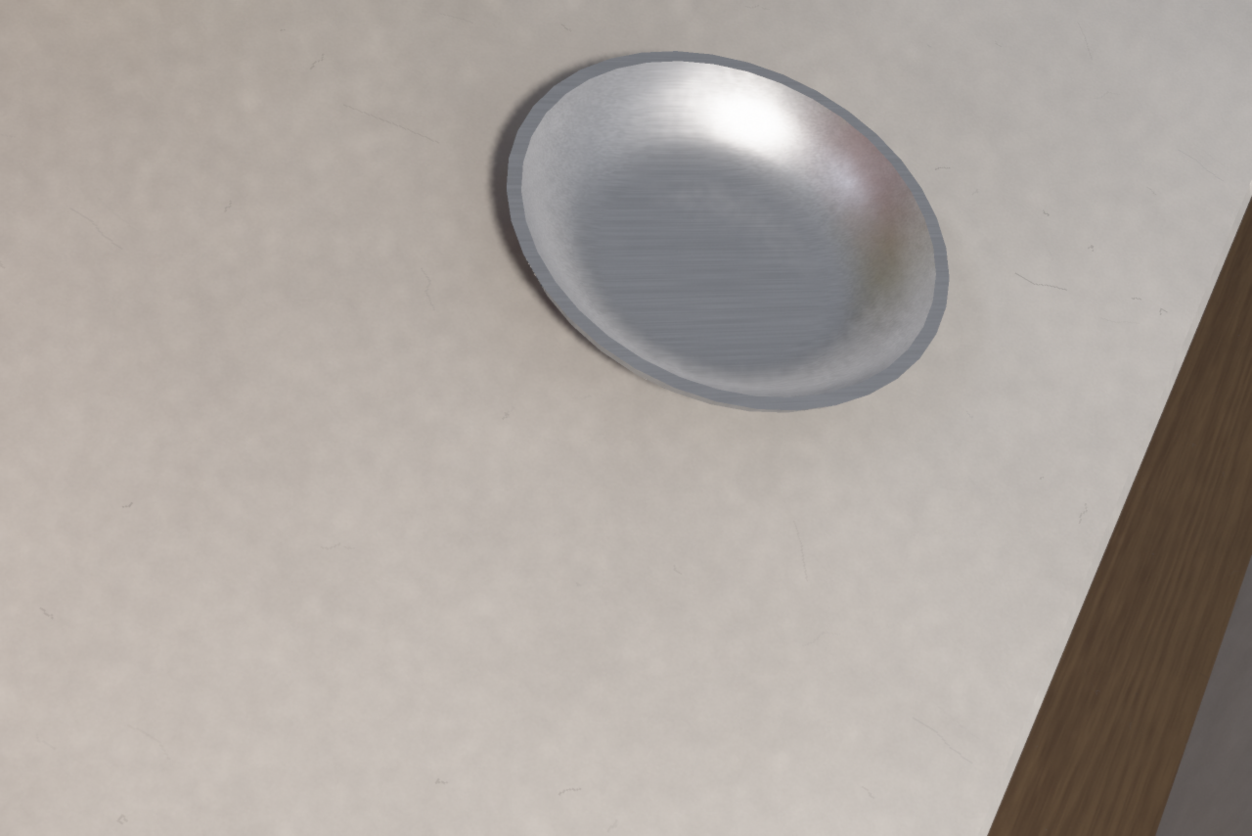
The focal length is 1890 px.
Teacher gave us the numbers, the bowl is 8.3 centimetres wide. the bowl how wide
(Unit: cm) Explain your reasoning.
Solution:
Actual size = 8.3 cm, as given
So the width is 8.3 cm.
